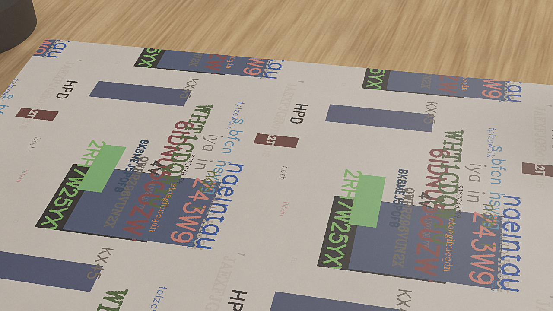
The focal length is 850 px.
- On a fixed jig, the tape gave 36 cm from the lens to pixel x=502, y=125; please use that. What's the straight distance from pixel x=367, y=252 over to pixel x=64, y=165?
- 13.2 cm
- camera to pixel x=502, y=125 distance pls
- 36 cm
